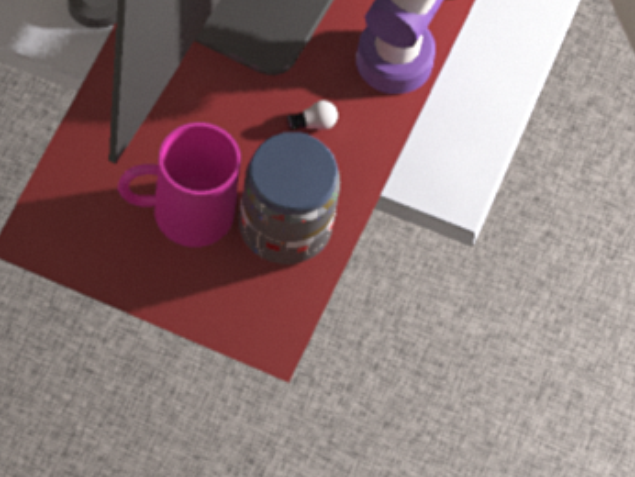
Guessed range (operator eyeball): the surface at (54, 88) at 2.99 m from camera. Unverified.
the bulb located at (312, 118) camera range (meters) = 3.39
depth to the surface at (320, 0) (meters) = 3.47
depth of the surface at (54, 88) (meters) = 4.22
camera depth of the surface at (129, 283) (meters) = 3.32
